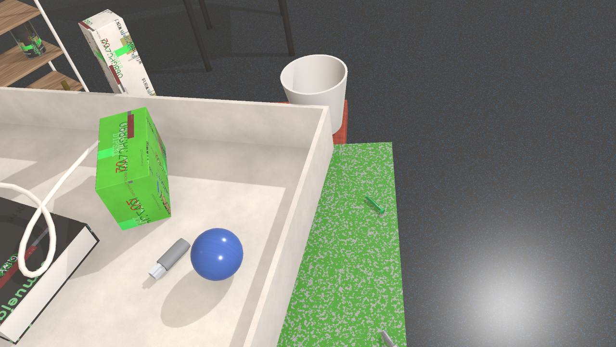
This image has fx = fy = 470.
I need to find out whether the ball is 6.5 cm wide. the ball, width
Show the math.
Depth ~ 50.2 cm
Edges: (193, 266), (240, 242)
Size in the image = sqrt((240 - 193)**2 + (266 - 242)**2) = 53 px
True size = depth * size in the image / focal length = 50.2 * 53 / 470 = 5.7 cm
